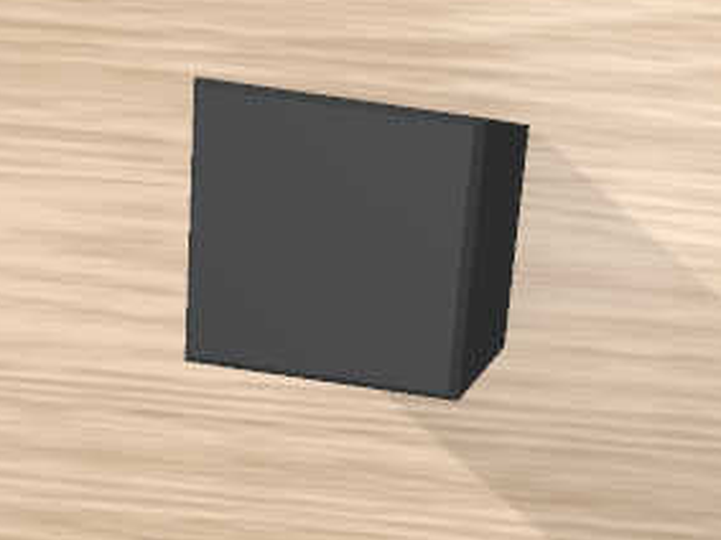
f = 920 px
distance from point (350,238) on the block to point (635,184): 4 cm
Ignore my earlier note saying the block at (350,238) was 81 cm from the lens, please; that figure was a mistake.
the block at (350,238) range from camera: 11 cm
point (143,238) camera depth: 15 cm
